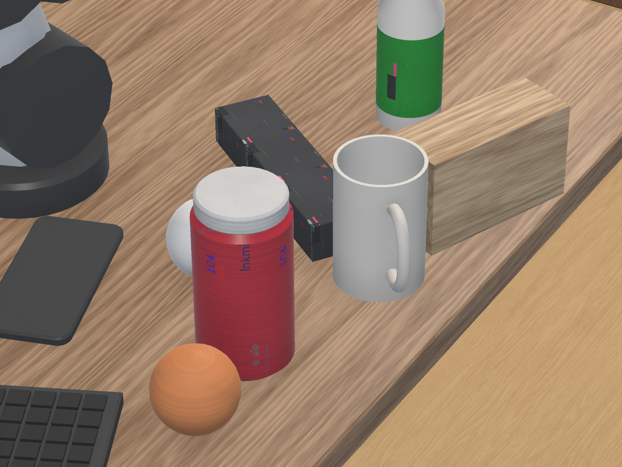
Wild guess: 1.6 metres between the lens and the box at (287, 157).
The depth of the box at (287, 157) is 1.79 metres.
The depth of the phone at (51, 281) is 1.69 metres.
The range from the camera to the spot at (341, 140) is 1.87 metres.
